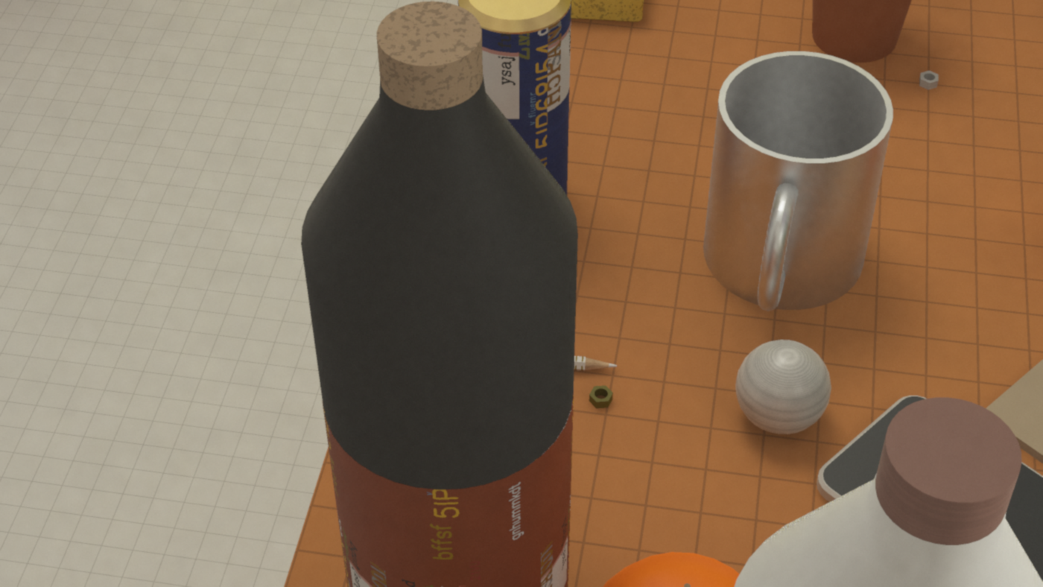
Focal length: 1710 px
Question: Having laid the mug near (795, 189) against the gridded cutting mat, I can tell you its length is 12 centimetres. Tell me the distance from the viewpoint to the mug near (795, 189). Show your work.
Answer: Real size = 12.0 cm (your figure)
Opposite edges: (784, 309), (811, 52)
Size in the image = √((811 - 784)² + (309 - 52)²) = 258 px
Depth = focal length · real size / size in the image = 1710 · 12.0 / 258 = 79.5 cm
